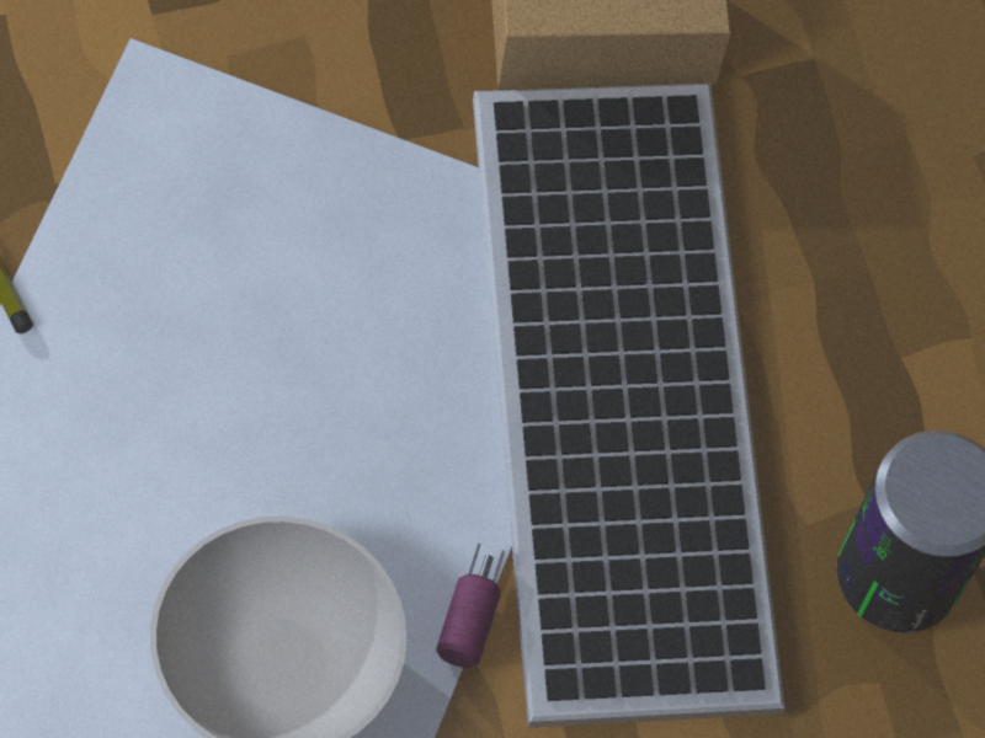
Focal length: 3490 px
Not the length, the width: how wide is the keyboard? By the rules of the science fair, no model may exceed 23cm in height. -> 13cm.
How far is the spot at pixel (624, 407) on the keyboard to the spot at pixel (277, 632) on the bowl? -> 22cm.
